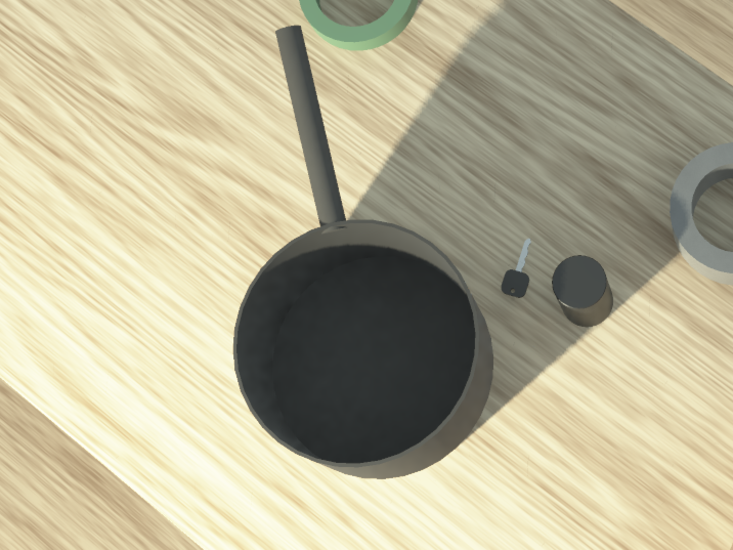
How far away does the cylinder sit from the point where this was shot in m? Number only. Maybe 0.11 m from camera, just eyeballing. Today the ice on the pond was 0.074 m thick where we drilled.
1.57
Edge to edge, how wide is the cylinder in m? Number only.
0.04
